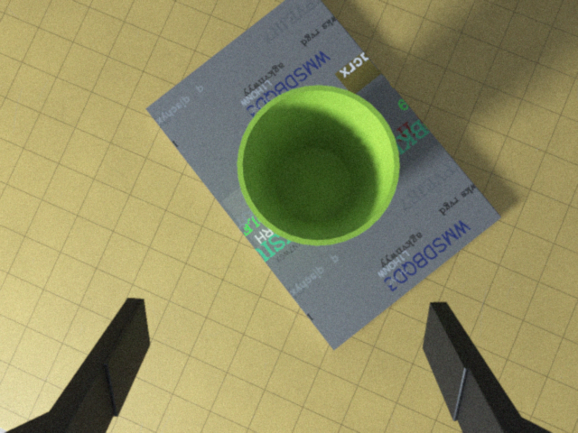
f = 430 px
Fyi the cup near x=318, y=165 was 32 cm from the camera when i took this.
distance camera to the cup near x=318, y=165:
32 cm
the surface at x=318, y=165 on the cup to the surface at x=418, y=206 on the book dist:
8 cm
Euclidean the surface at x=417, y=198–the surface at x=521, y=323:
12 cm
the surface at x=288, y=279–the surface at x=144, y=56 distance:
21 cm
